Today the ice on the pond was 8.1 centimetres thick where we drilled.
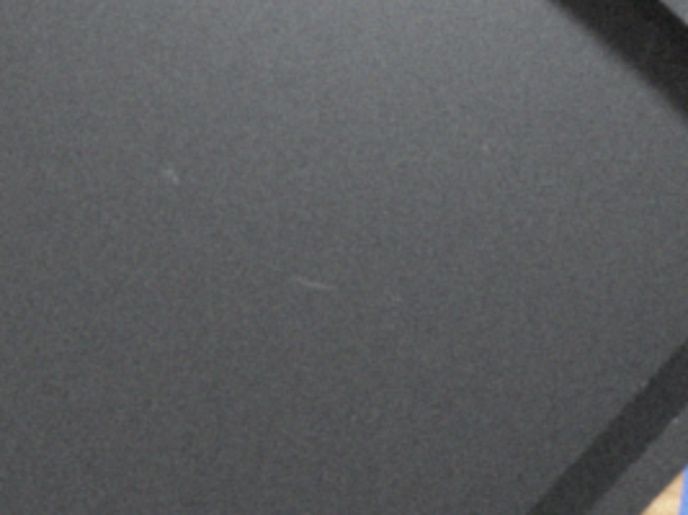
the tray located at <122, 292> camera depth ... 12.7 centimetres.
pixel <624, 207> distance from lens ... 12.1 centimetres.
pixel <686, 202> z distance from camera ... 12 centimetres.
